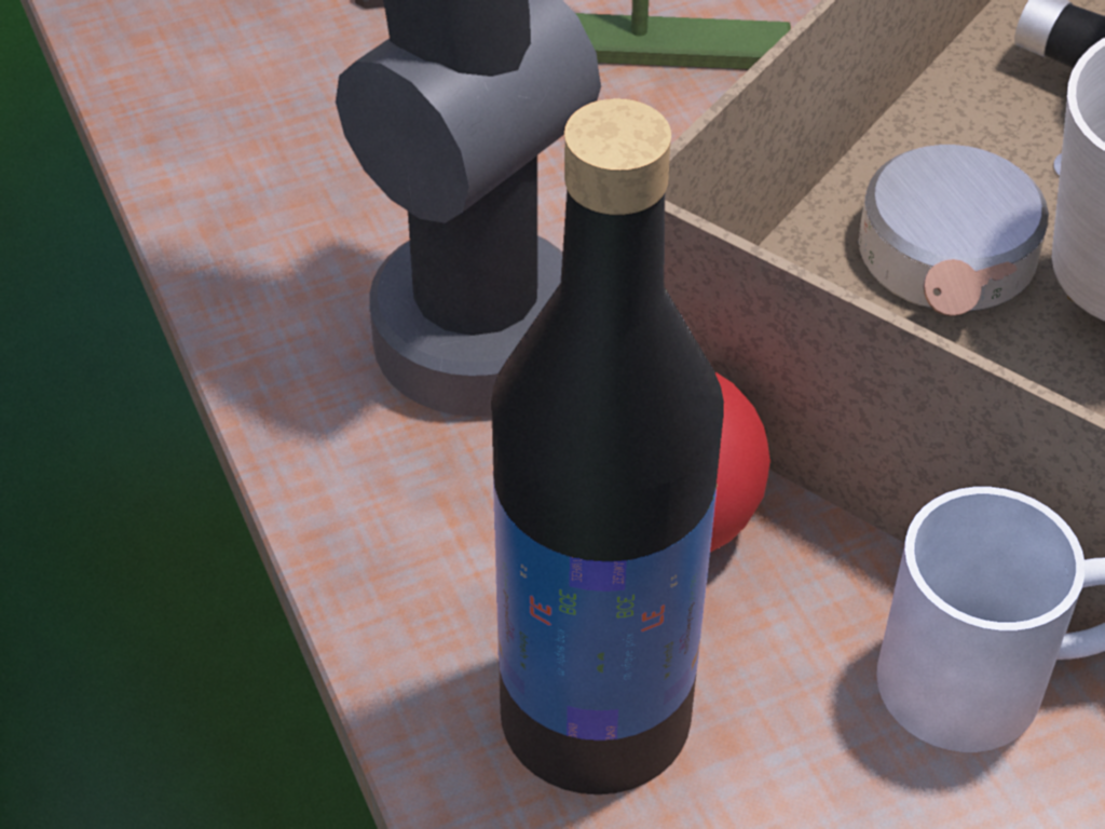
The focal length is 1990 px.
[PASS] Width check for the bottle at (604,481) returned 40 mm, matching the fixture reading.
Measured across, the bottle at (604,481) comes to 40 mm.
